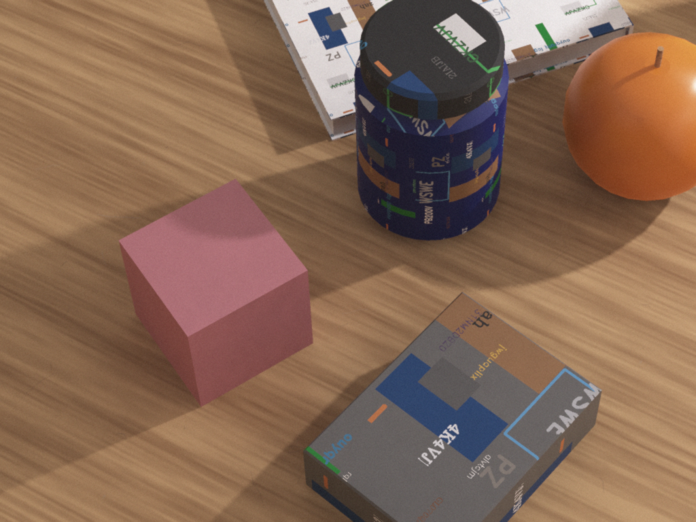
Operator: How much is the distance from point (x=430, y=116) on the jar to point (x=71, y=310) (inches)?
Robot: ~6.7 inches
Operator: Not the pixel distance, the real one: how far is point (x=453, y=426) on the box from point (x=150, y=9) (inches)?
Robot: ~10.7 inches
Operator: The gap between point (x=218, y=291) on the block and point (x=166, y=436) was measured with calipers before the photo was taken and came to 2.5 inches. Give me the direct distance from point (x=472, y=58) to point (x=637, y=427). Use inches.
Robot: ~5.9 inches
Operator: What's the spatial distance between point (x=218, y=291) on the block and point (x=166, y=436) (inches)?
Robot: 2.5 inches
